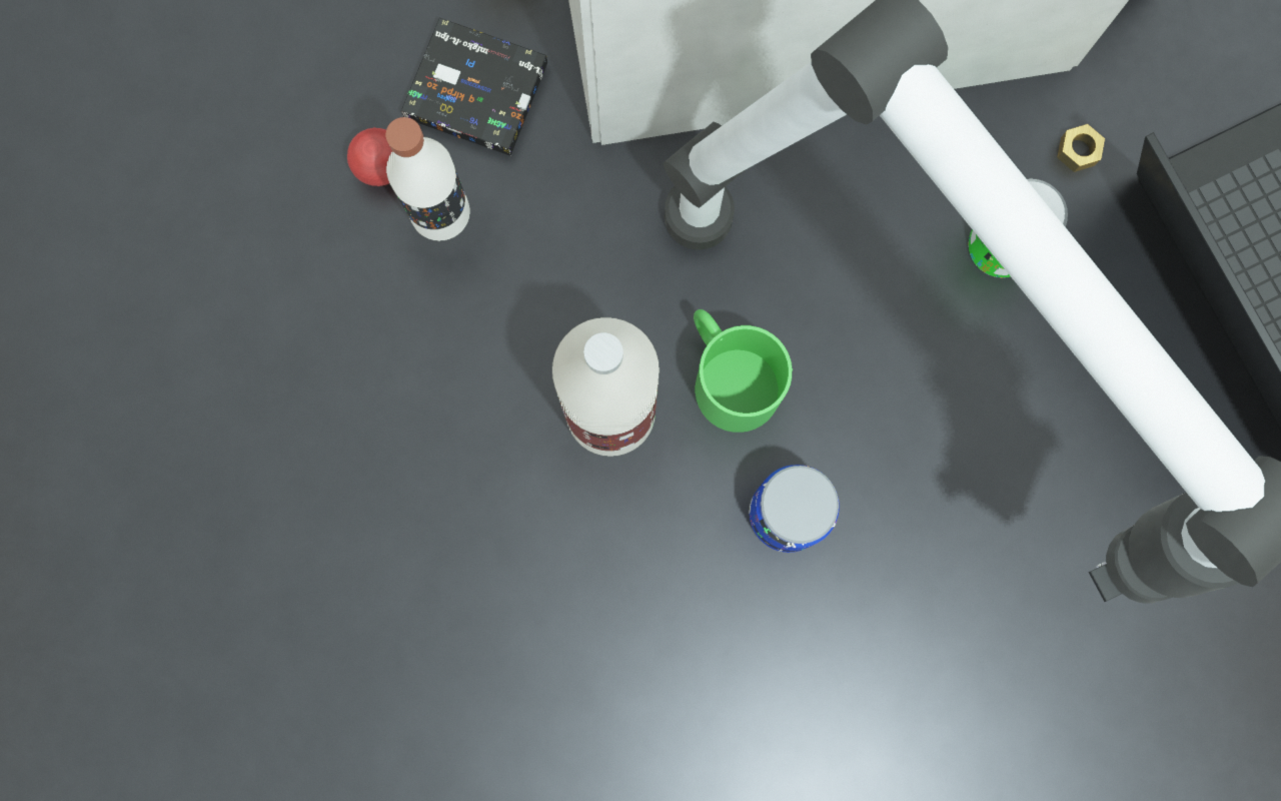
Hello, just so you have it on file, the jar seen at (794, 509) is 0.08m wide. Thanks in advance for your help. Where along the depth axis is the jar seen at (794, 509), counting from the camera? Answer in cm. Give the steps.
True size = 8.0 cm (as stated)
Edges: (762, 541), (826, 477)
Size in the image = √((826 - 762)² + (541 - 477)²) = 91 px
Focal length ≈ 1450 px
Depth = focal length · true size / size in the image = 1450 · 8.0 / 91 = 127.5 cm
